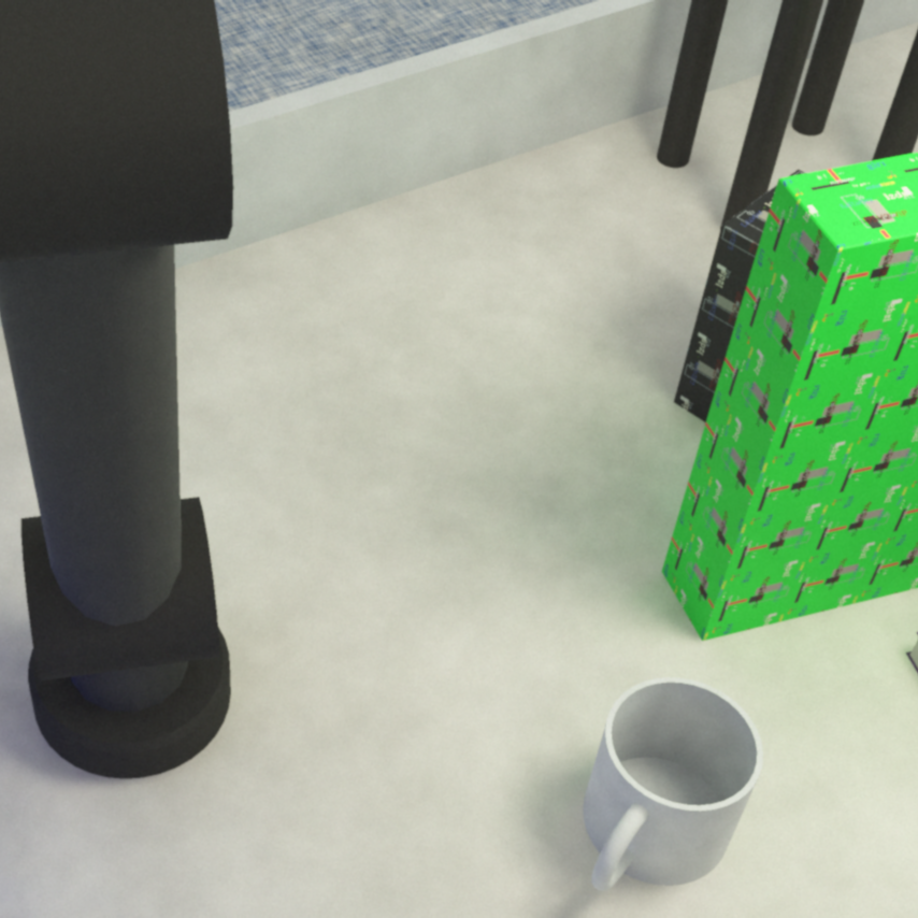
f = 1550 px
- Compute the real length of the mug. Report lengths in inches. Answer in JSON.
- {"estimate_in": 4.4}
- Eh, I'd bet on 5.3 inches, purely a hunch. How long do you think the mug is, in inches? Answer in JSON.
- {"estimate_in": 4.4}
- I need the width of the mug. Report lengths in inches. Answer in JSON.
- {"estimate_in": 3.1}
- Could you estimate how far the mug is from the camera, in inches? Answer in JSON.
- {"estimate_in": 35}
